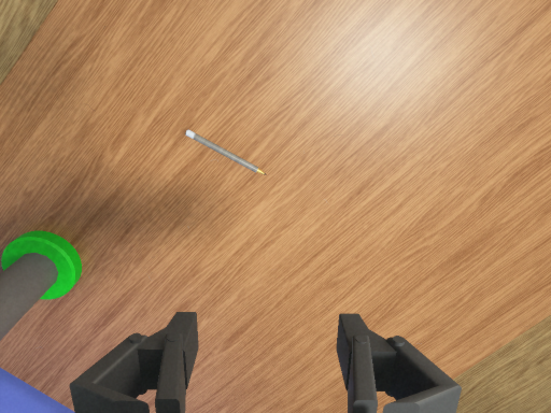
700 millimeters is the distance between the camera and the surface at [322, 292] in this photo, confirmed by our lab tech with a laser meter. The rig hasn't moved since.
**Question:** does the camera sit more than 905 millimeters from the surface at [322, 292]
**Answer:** Nope

